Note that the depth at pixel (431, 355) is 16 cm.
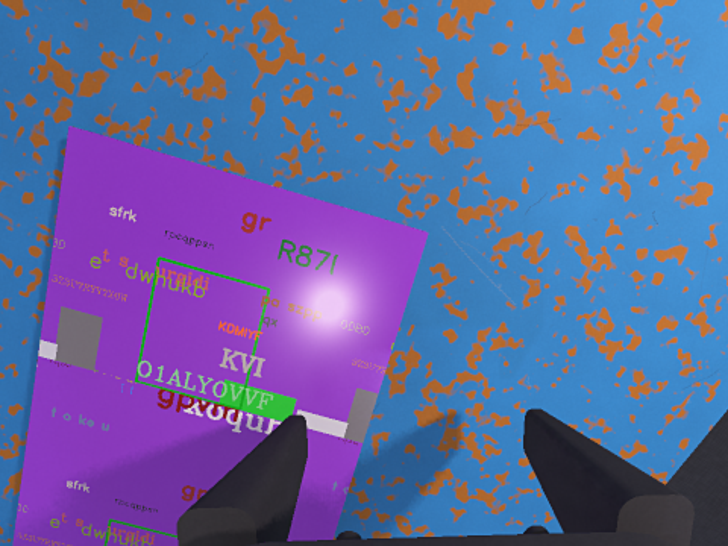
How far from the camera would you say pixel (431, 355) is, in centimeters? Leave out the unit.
16
